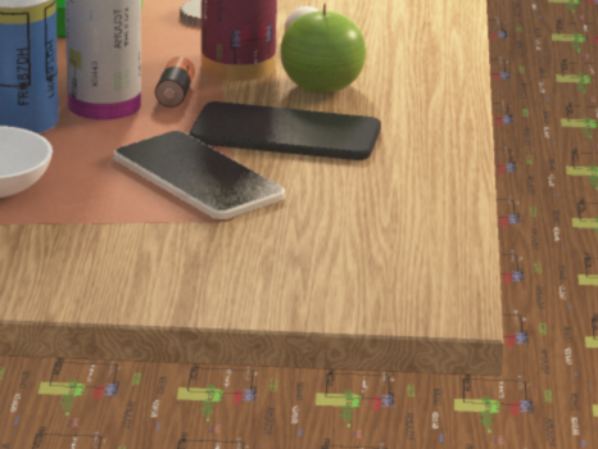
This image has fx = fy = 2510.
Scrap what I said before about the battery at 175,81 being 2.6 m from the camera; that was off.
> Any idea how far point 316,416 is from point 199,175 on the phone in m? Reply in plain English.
I'd say 1.54 m.
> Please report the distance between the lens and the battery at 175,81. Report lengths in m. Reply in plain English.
It's roughly 2.11 m from the lens.
